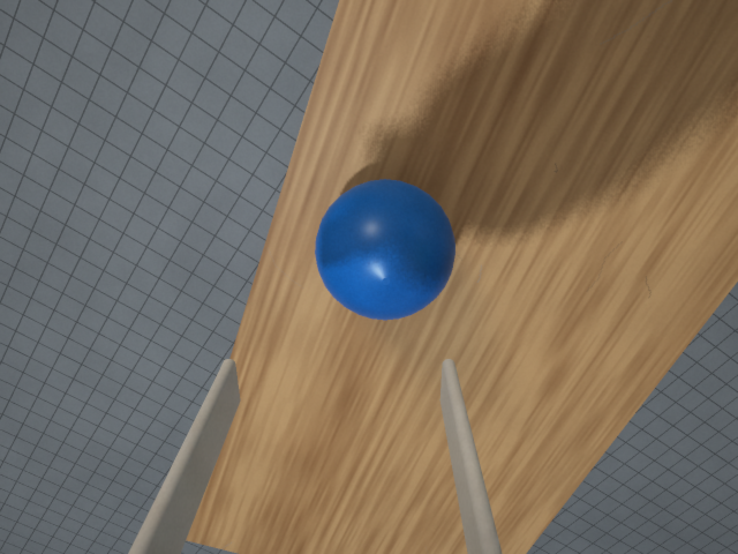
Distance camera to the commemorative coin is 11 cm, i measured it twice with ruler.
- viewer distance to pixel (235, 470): 30.6 cm.
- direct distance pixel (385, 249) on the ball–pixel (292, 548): 24.8 cm.
